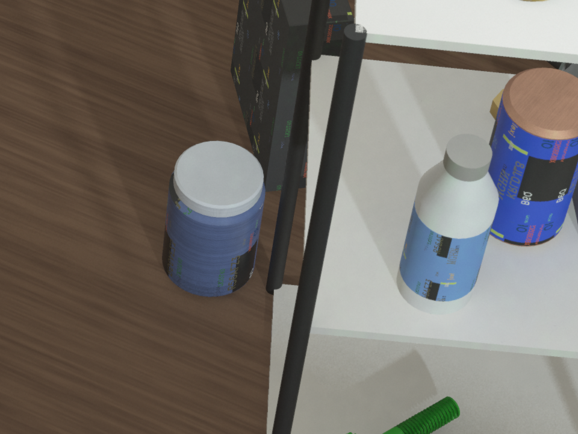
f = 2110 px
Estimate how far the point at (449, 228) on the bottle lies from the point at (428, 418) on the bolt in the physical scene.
around 1.2ft
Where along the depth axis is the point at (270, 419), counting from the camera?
around 5.7ft
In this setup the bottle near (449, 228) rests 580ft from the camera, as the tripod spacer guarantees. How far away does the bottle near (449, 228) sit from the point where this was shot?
Roughly 4.5ft. The 580ft figure must have the wrong number or unit.
